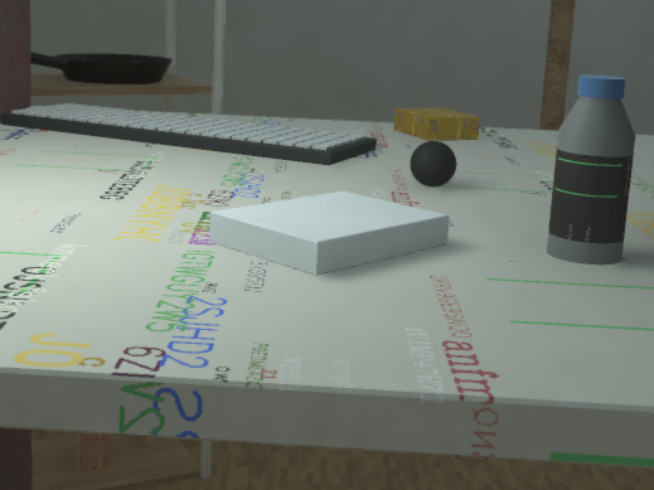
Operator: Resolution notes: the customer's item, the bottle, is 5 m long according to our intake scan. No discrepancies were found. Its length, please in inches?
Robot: I think there's been a mix-up: it looks like 5 in, not 5 m.
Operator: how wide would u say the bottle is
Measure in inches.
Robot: It measures about 2 in.
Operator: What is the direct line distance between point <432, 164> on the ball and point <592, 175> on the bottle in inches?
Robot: About 10 in apart.
